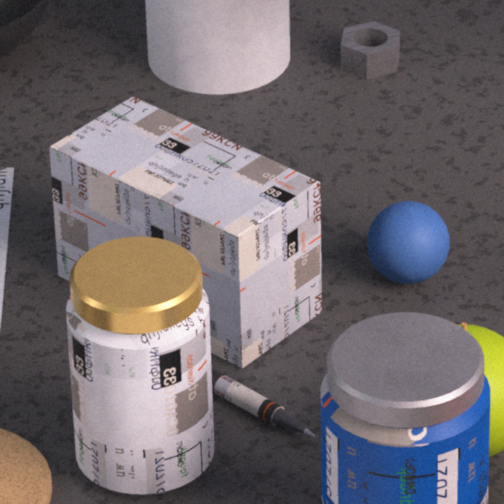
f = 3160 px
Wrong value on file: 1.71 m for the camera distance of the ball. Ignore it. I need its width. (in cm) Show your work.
Depth ≈ 161.8 cm
Edges: (367, 242), (449, 242)
Size in pixels = 449 - 367 = 82 px
Actual size = depth × size in pixels / focal length = 161.8 × 82 / 3160 = 4.2 cm
